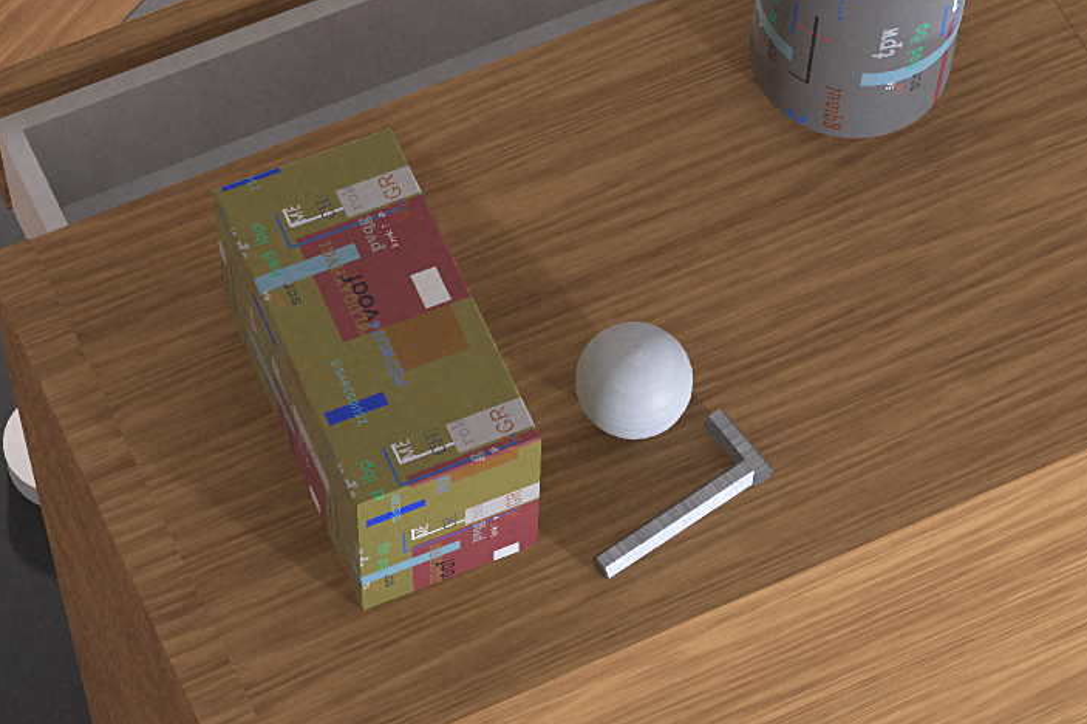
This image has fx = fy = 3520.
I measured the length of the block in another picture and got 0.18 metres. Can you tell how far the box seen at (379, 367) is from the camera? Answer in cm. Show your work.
Real size ~ 14.7 cm
Edge pixels: (290, 162), (471, 568)
Size in pixels = sqrt((471 - 290)**2 + (568 - 162)**2) = 445 px
Distance = focal length * real size / size in pixels = 3520 * 14.7 / 445 = 116.3 cm
